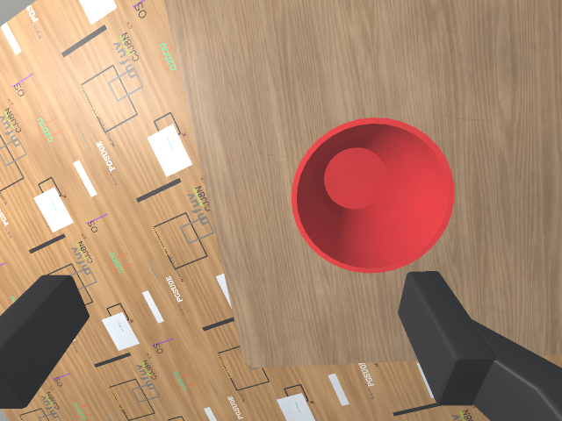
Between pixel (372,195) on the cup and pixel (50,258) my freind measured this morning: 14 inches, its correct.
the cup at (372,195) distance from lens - 10.7 inches
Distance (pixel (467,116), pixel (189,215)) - 10.4 inches
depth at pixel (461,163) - 10.2 inches
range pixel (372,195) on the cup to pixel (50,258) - 14 inches
